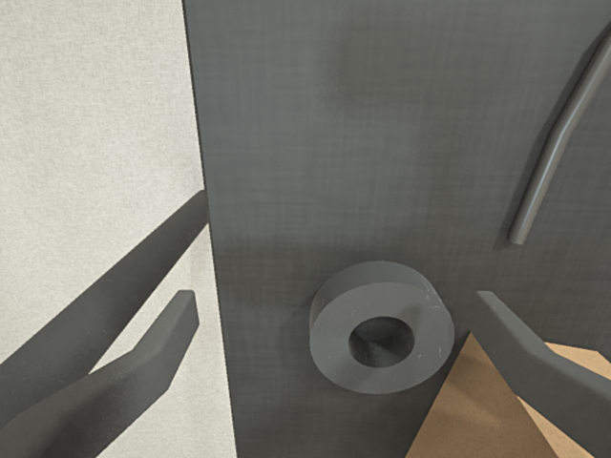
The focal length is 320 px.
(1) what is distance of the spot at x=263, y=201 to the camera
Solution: 14 centimeters
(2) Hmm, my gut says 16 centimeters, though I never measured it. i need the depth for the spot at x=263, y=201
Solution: 14 centimeters
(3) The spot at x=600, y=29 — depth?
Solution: 12 centimeters
